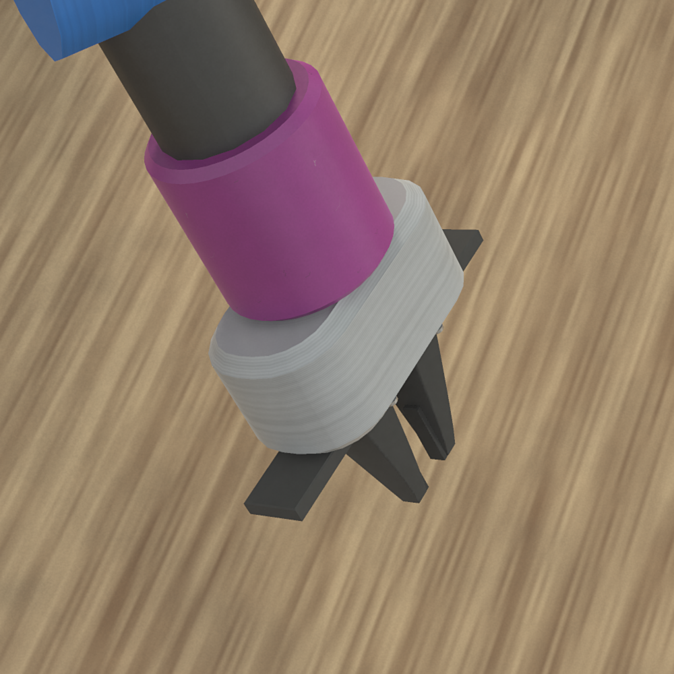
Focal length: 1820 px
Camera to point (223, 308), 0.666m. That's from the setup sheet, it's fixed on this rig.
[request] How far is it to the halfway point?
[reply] That would be 0.333m.
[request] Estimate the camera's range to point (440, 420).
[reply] 0.549m.
